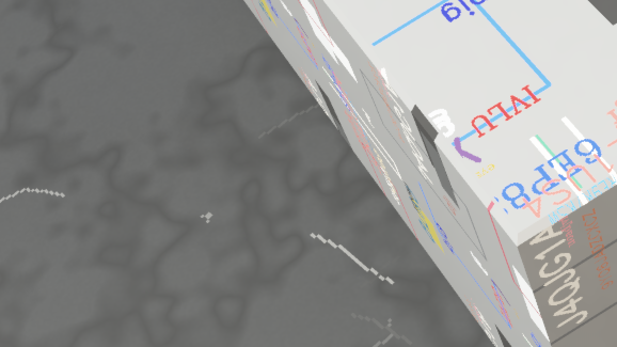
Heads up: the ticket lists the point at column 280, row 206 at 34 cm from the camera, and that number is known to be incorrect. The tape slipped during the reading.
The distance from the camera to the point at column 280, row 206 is 25 cm.
